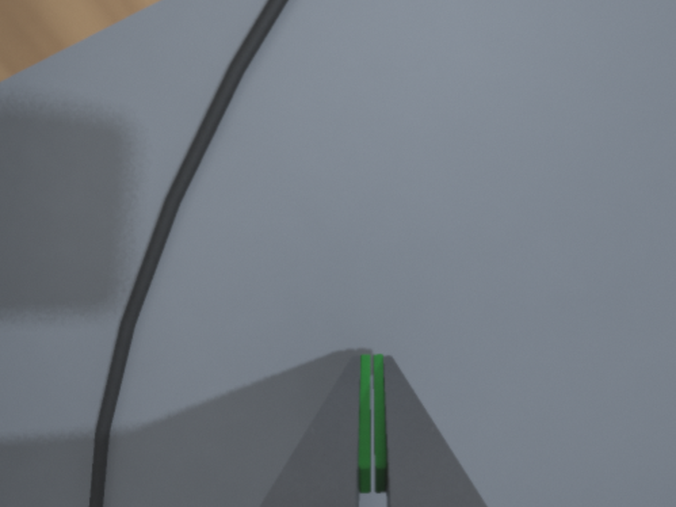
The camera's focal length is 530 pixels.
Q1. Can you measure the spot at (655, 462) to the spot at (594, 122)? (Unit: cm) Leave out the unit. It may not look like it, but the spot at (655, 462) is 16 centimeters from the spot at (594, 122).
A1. 16

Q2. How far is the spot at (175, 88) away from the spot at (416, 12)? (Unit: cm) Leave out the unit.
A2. 6.9

